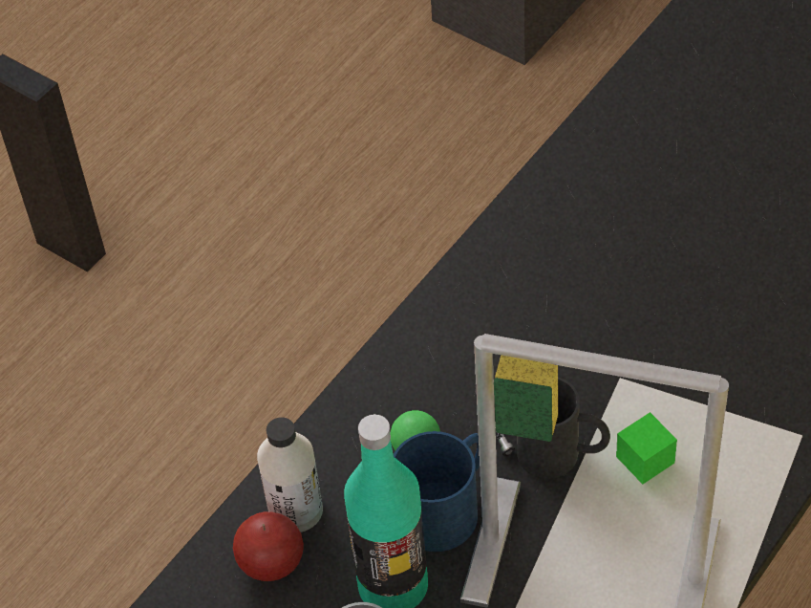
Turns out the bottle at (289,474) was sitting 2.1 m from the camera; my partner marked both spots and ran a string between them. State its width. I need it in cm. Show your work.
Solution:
Distance from the camera ≈ 210.0 cm (as stated)
Edges: (262, 480), (316, 469)
Size in the image = √((316 − 262)² + (480 − 469)²) = 55 px
Focal length ≈ 1970 px
Physical size = distance from the camera × size in the image ÷ focal length = 210.0 × 55 ÷ 1970 = 5.9 cm
